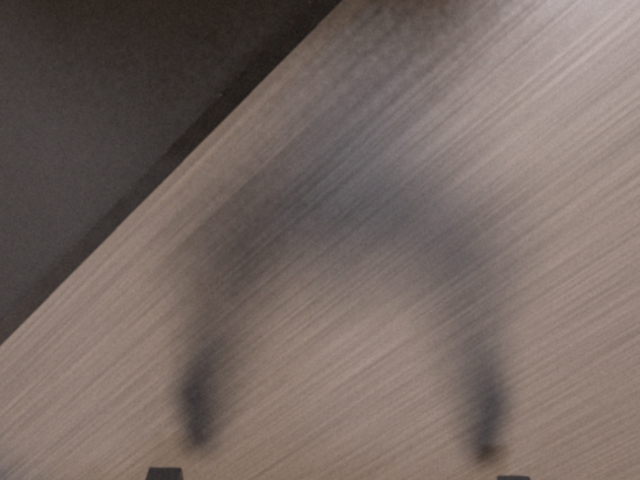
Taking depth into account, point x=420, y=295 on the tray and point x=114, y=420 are 7 cm apart.
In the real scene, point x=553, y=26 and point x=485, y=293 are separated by 5 cm, point to point.
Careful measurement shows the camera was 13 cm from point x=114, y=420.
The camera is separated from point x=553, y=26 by 8 cm.
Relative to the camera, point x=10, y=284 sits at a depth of 12 cm.
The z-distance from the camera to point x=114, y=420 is 13 cm.
